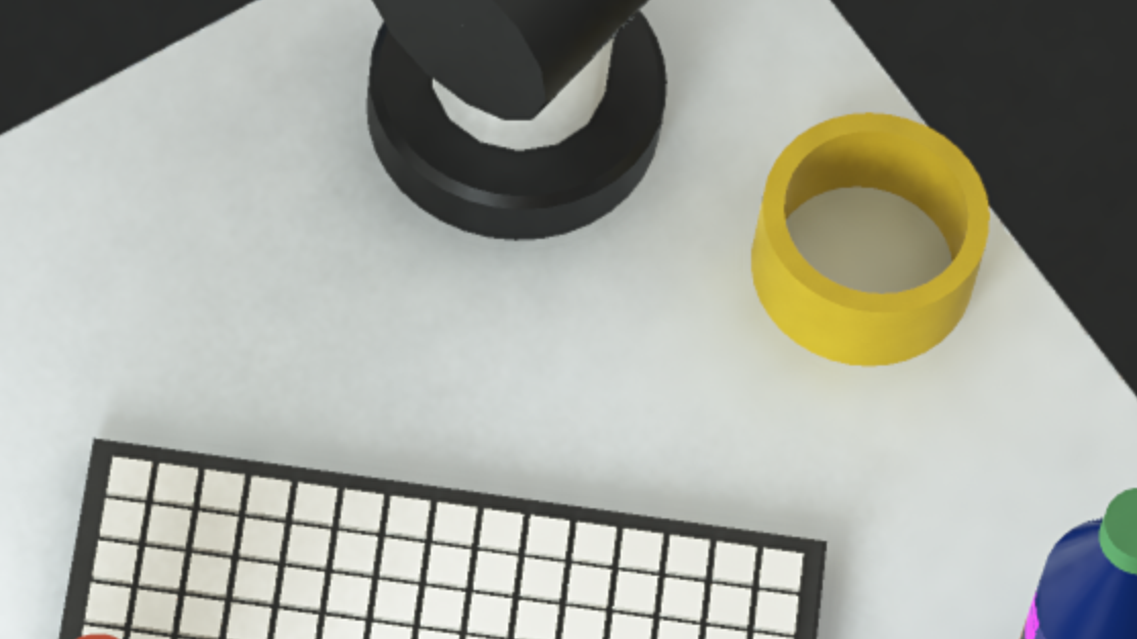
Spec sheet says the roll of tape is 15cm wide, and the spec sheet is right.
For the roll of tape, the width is 15cm.
